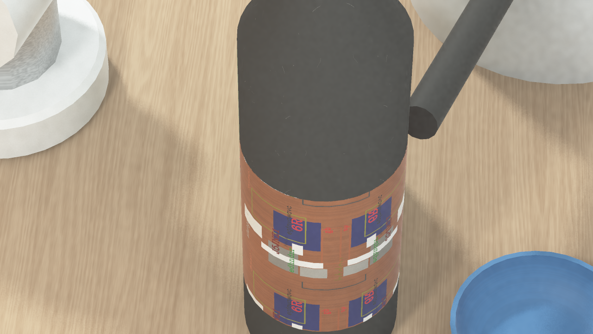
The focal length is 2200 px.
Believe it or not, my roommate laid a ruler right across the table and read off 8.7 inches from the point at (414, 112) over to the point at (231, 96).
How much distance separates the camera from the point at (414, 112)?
The depth is 46.3 inches.
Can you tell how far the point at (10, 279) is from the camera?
It's 50.4 inches away.
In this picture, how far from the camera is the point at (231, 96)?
Depth: 54 inches.
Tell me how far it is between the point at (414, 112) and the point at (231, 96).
It comes to 8.7 inches.
